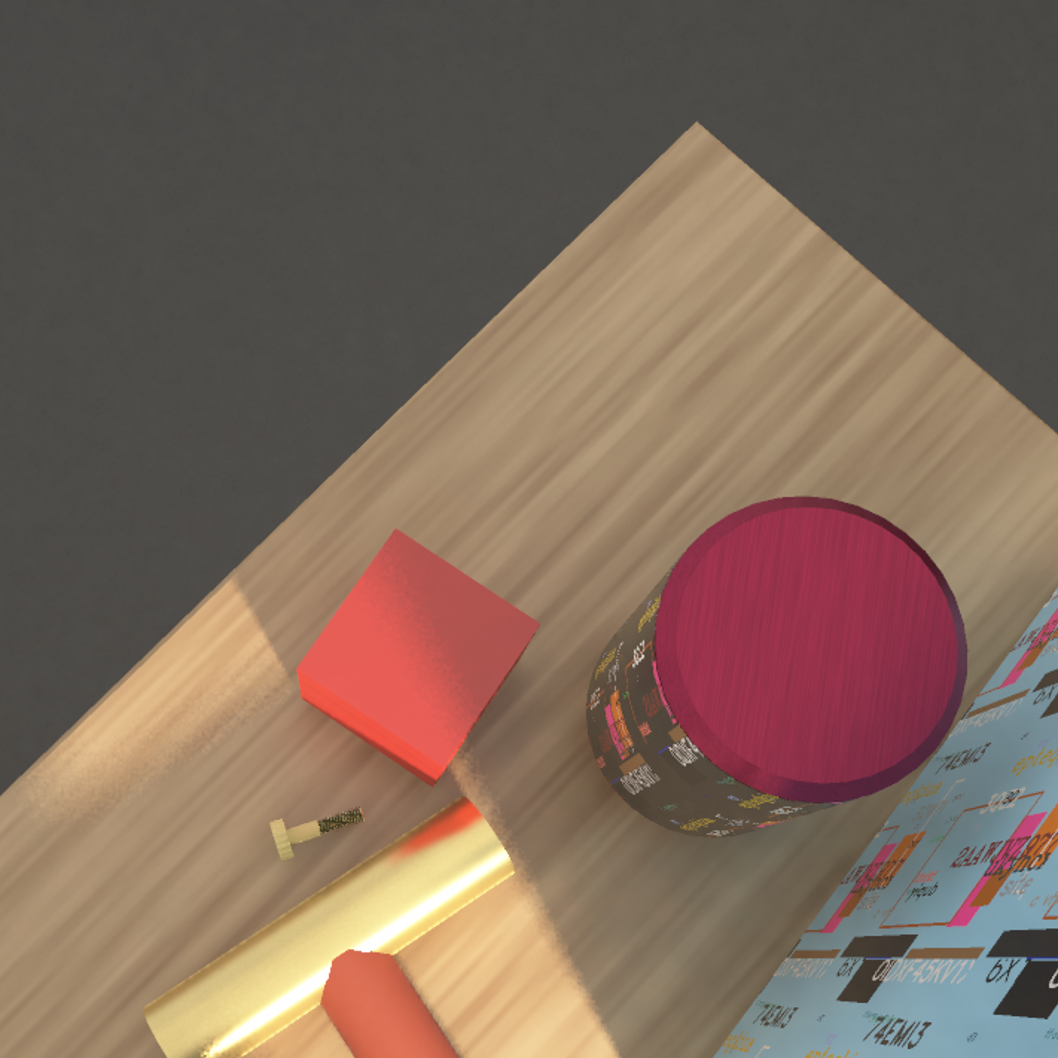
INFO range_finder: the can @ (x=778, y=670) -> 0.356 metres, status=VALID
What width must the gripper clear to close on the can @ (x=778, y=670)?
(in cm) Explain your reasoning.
Depth = 35.6 cm (your figure)
Edges: (725, 516), (816, 811)
Size in pixels = √((816 − 725)² + (811 − 516)²) = 309 px
Focal length ≈ 1490 px
Real size = depth × size in pixels / focal length = 35.6 × 309 / 1490 = 7.4 cm
